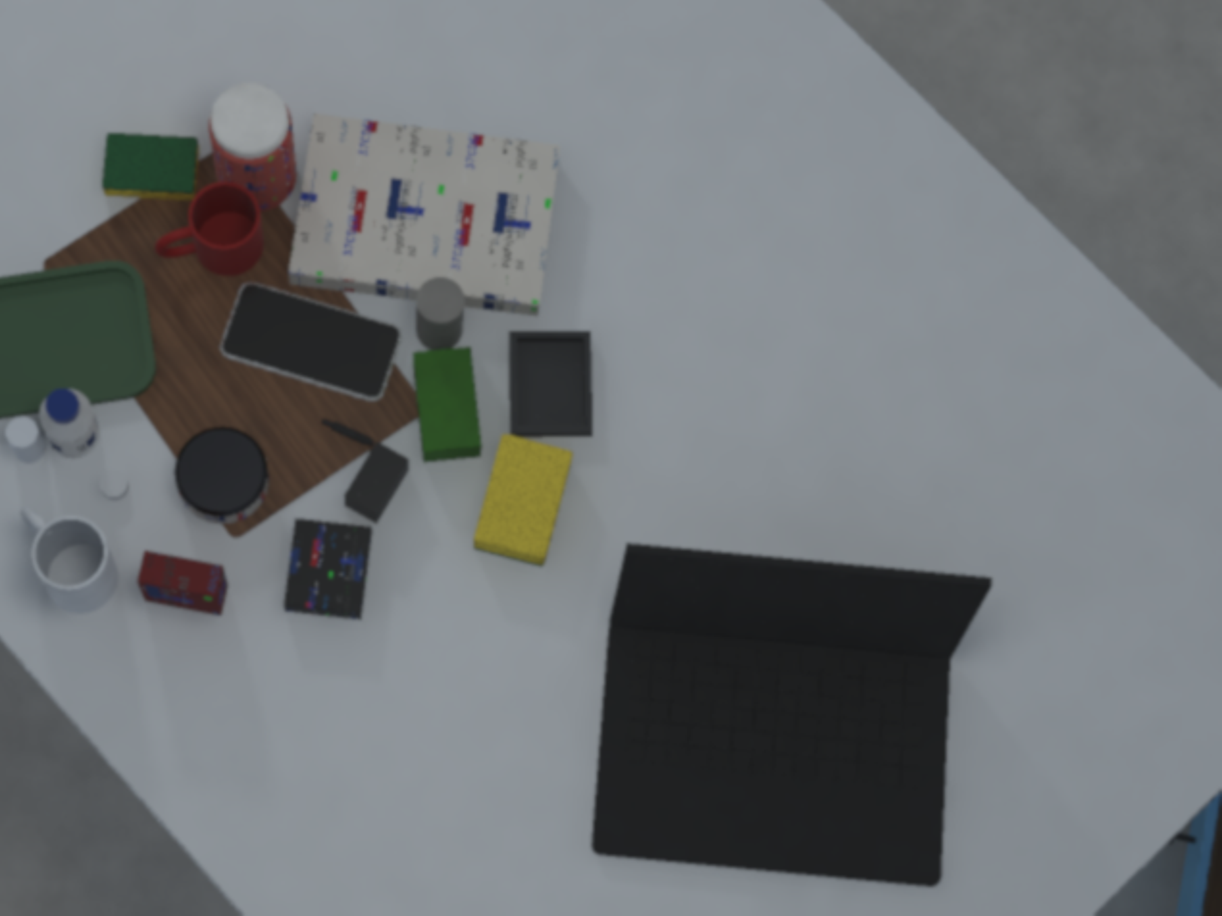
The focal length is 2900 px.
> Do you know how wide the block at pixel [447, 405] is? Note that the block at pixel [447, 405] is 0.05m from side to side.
0.05m
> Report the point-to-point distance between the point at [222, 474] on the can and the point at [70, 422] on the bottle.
Roughly 0.14m
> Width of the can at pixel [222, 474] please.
Roughly 0.08m
